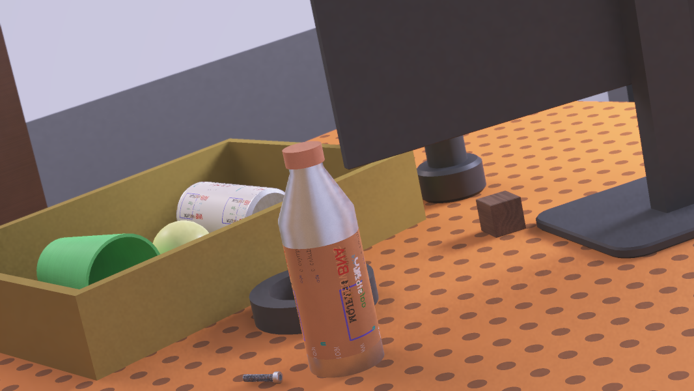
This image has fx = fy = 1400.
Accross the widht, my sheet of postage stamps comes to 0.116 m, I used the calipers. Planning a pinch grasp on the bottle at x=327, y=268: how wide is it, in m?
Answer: 0.058
